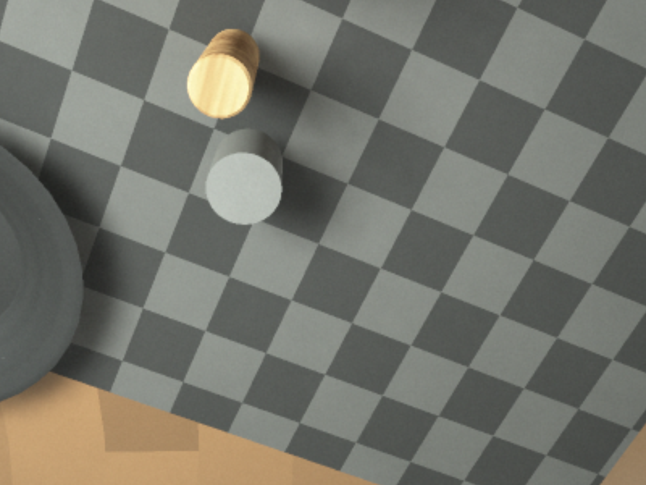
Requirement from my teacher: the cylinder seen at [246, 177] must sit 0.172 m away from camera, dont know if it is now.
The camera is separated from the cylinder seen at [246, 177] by 0.273 m.
